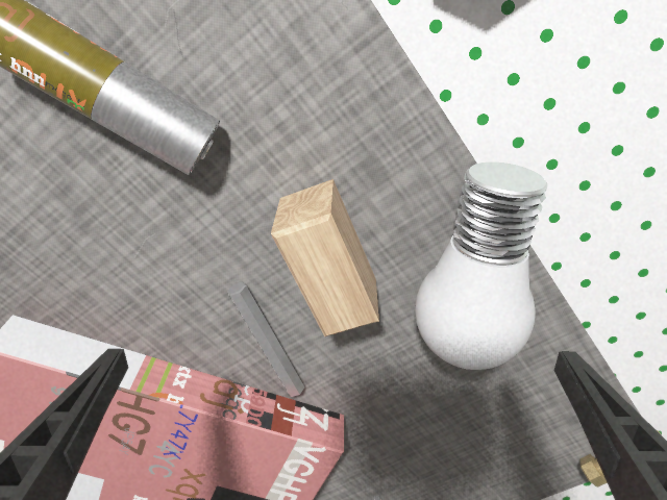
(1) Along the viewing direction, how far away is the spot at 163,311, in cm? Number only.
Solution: 22.3
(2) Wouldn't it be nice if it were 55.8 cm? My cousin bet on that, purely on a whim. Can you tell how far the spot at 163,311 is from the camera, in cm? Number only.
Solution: 22.3
